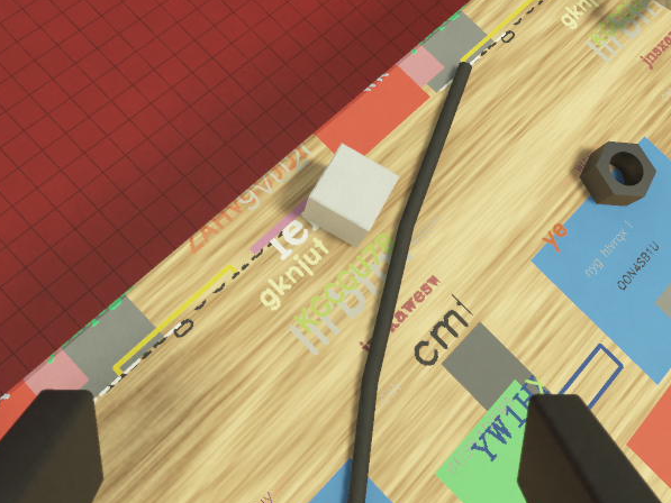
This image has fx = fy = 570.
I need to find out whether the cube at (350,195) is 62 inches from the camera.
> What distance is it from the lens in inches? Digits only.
9
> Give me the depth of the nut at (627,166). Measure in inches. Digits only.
11
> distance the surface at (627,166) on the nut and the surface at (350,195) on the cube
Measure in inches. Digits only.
6
